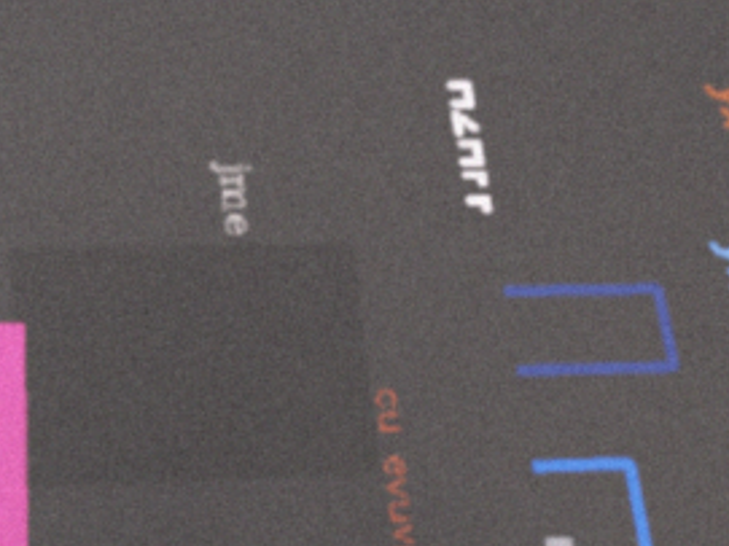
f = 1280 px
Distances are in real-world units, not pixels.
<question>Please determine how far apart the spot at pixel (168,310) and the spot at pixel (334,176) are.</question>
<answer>4.1 centimeters</answer>
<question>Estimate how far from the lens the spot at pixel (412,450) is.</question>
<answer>21.3 centimeters</answer>
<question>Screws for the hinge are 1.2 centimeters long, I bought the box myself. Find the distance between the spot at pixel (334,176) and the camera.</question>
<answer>23.2 centimeters</answer>
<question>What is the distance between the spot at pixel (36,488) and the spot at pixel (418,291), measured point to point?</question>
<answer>7.4 centimeters</answer>
